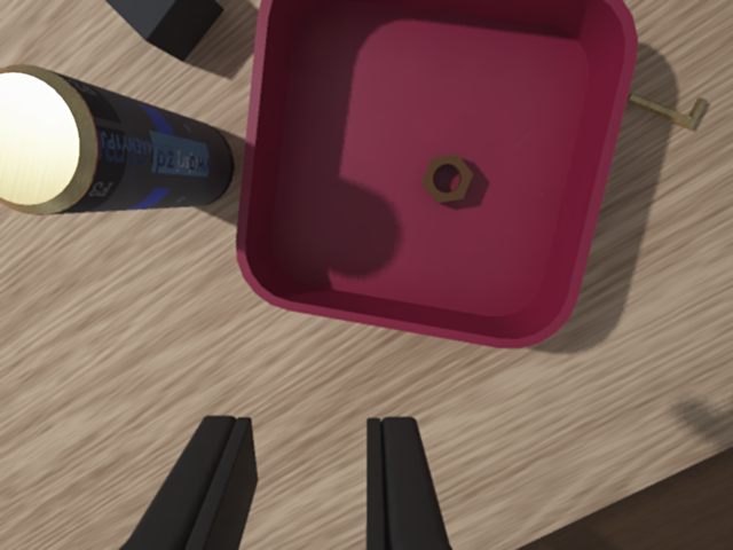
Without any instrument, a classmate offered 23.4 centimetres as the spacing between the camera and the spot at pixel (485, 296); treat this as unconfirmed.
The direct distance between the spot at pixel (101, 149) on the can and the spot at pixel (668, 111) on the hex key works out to 28.2 centimetres.
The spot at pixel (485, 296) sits 28.5 centimetres from the camera.
